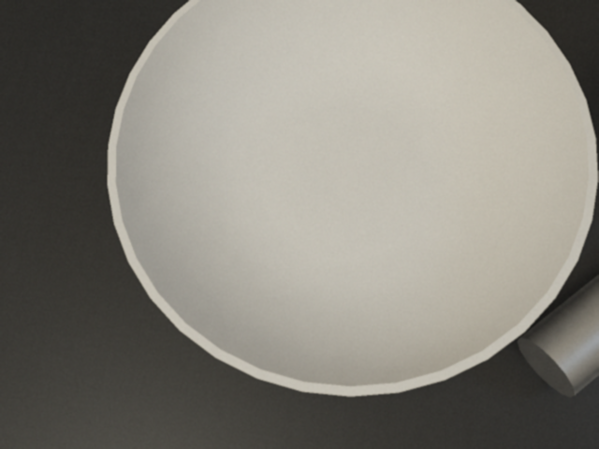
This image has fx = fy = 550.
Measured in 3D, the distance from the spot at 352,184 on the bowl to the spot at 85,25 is 15.7 cm.
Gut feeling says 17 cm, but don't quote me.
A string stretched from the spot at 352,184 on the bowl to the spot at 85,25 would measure 15.7 cm.
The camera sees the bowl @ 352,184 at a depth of 24.1 cm.
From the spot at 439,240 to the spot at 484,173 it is 3.4 cm.
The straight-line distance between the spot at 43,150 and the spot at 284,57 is 12 cm.
